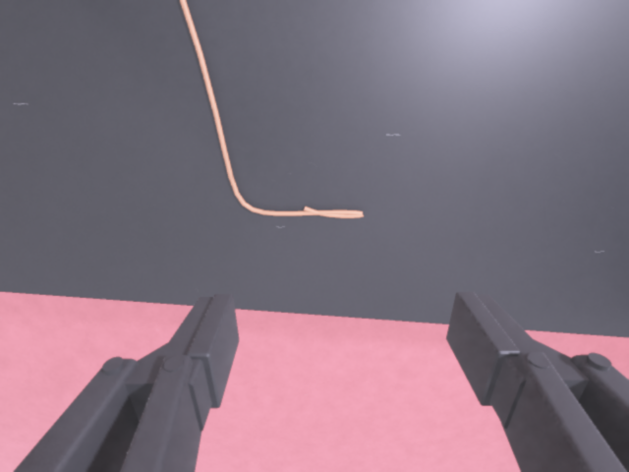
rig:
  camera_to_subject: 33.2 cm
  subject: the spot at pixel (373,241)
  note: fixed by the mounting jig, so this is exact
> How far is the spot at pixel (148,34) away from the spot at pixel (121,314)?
98.7 cm.
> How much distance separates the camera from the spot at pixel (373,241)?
33.2 cm.
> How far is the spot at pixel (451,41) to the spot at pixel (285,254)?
24.2 cm.
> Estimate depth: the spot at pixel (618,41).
25.6 cm.
